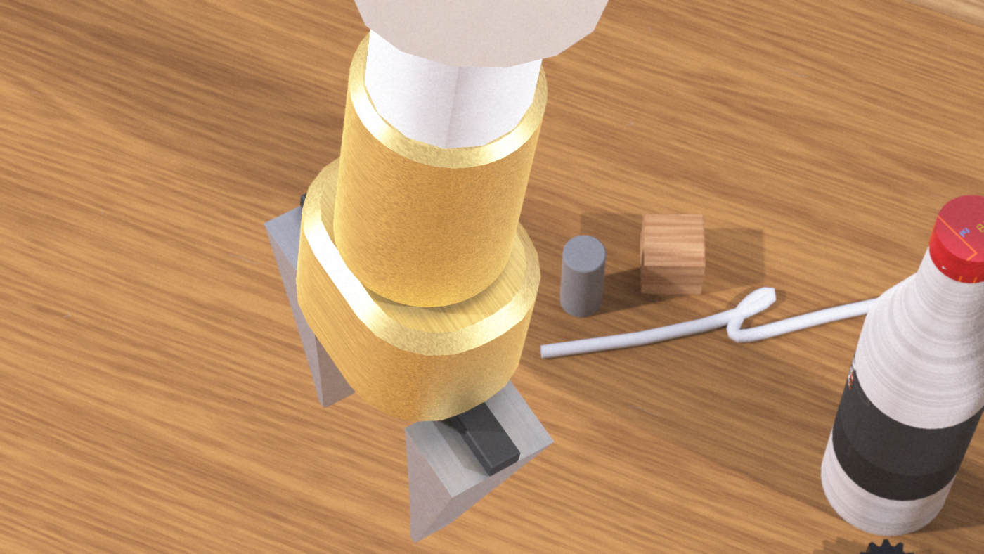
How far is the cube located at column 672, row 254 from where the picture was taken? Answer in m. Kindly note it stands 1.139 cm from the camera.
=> It looks closer to 1.139 metres, so I'd double-check that 1.139 cm.
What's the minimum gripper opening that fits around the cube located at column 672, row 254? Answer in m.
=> About 0.031 metres across.
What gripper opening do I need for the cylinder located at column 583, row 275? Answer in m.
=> roughly 0.02 metres
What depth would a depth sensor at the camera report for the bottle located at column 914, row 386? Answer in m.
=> Around 0.976 metres.
